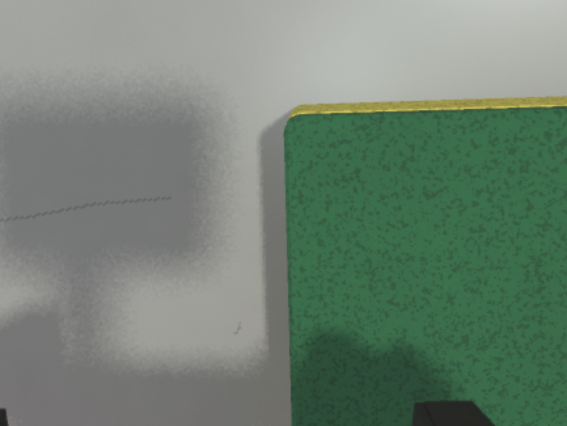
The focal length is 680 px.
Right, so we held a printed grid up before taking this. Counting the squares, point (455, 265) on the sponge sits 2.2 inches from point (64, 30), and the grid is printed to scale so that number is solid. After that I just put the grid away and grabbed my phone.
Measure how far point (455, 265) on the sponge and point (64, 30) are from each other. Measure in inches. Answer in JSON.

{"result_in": 2.2}

